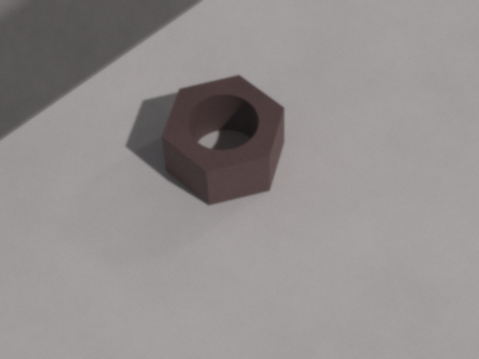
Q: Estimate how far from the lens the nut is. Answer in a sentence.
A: The camera sees the nut at a depth of 48 cm.
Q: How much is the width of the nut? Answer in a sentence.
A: The nut measures 4.3 cm across.
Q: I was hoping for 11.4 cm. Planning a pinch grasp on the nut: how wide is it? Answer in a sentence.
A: The true width of the nut is 4.3 cm.
